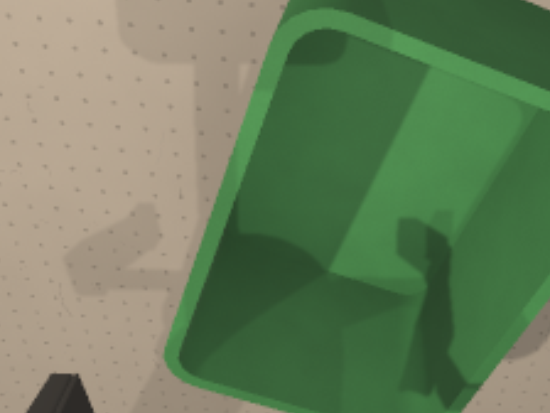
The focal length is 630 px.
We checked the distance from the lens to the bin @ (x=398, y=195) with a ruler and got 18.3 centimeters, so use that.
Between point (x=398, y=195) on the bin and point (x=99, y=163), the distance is 8.8 centimeters.
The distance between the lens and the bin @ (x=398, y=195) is 18.3 centimeters.
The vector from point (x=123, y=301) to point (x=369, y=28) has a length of 15.8 centimeters.
